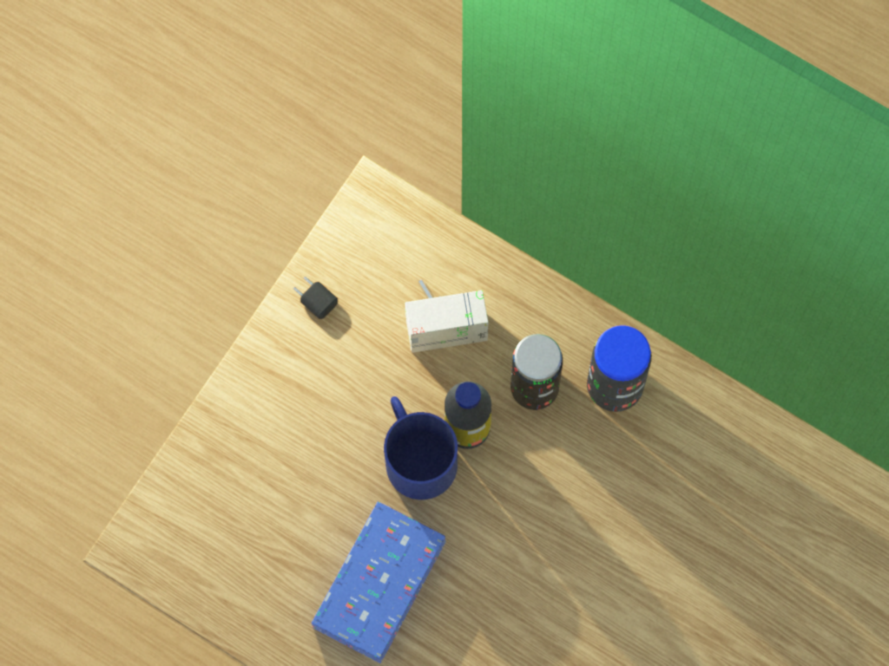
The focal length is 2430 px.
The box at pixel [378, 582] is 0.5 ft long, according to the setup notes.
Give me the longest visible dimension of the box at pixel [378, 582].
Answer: 0.5 ft end to end.
